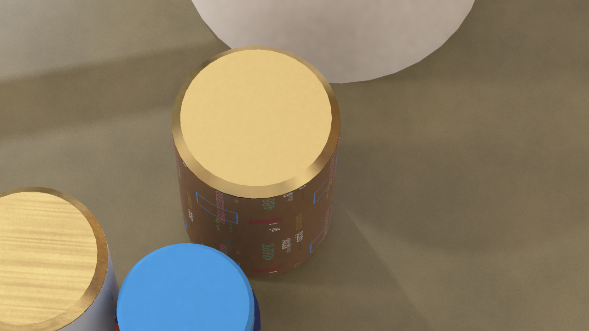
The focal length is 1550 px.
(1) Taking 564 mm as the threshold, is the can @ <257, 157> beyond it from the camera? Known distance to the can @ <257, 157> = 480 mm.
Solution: no
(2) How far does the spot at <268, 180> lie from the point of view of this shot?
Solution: It's 477 mm away.
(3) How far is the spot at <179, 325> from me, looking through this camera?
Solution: It's 454 mm away.
